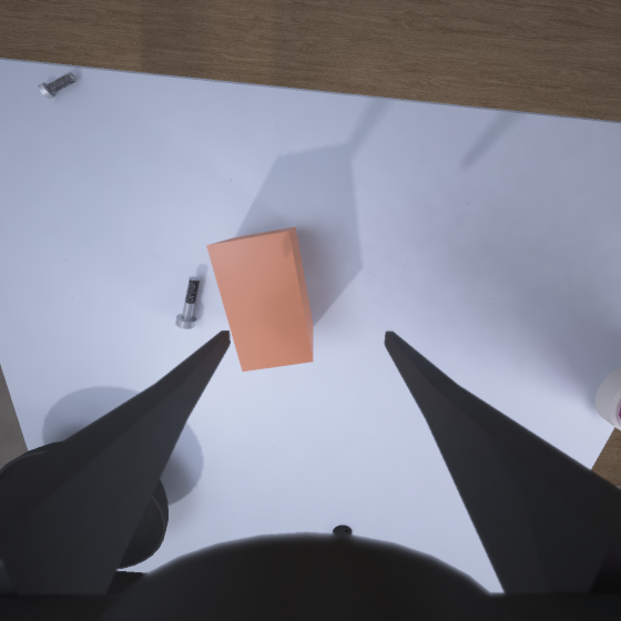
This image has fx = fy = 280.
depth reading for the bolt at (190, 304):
11 inches
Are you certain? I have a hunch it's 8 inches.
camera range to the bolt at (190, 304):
11 inches
